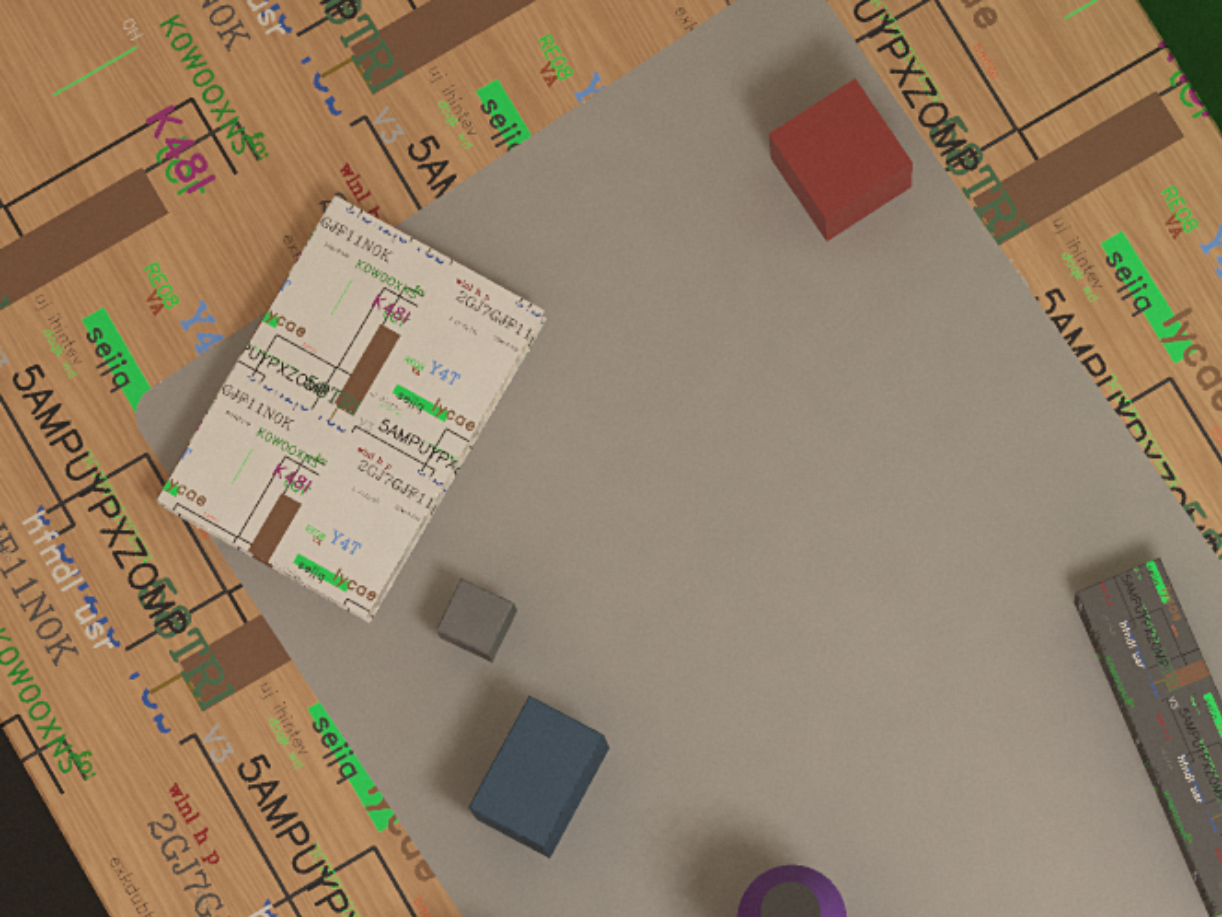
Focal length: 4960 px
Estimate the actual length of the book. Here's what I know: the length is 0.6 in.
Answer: Roughly 0.6 feet. The 0.6 in figure must have the wrong number or unit.
